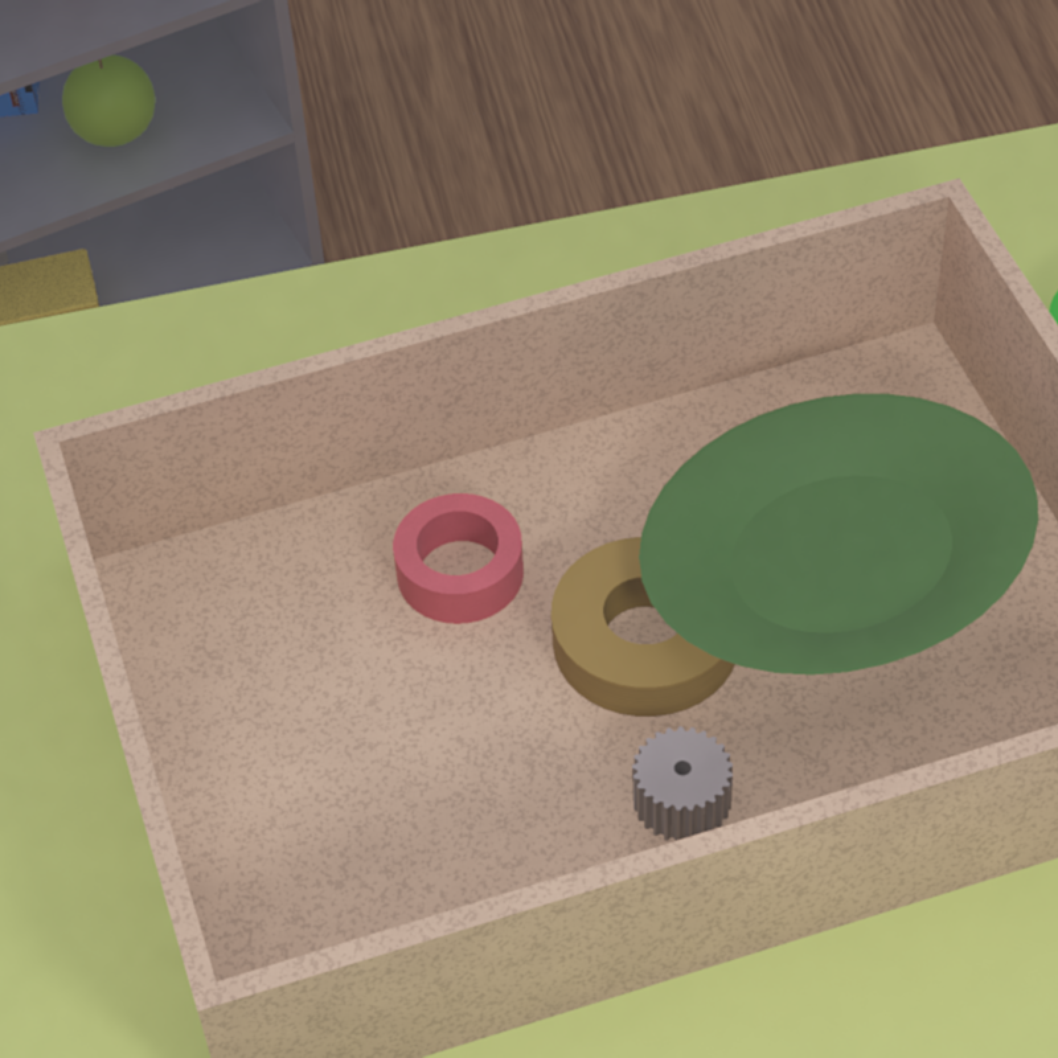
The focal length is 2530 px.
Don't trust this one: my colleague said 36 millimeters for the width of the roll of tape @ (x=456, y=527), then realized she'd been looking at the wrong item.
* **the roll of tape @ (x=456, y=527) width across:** 49 millimeters
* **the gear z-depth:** 899 millimeters
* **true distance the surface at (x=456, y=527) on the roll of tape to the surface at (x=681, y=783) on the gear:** 155 millimeters
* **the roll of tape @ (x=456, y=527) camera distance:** 998 millimeters
